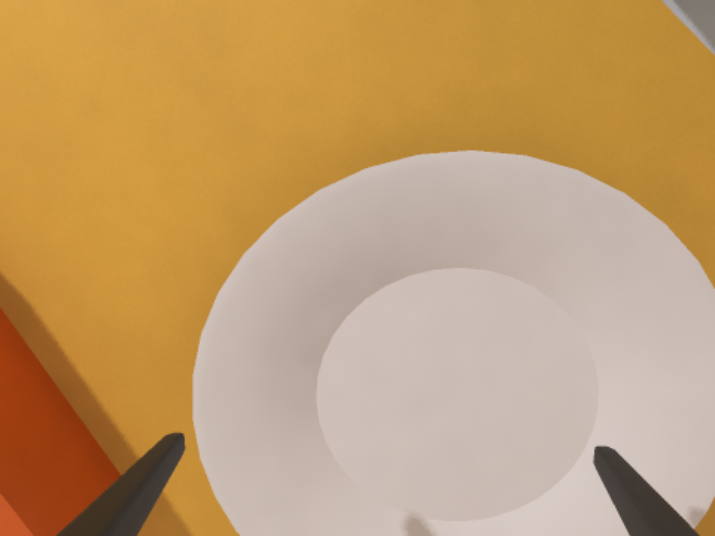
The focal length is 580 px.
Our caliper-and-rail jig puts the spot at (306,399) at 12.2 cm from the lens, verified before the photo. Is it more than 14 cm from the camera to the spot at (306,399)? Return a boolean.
False

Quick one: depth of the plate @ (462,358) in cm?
11.8

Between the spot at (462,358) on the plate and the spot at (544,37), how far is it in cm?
6.3

